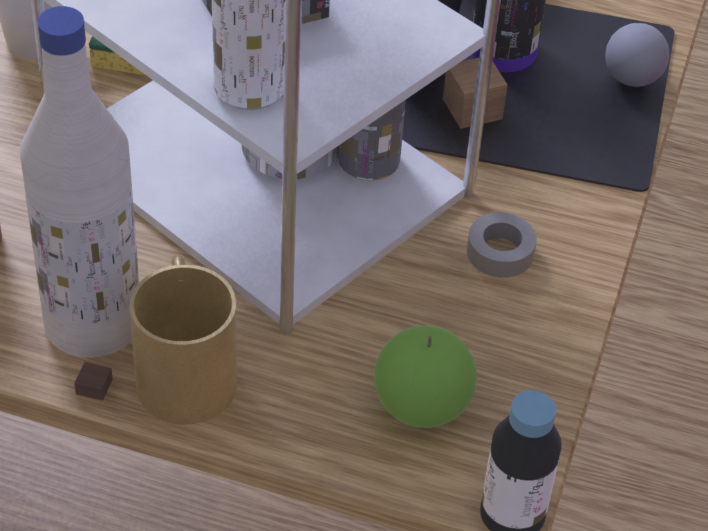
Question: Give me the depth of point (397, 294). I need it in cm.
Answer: Maybe 136.2 cm.

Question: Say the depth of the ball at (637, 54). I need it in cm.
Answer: 149.9 cm from the camera.

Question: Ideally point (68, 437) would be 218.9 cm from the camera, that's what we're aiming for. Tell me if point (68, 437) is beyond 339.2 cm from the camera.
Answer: no

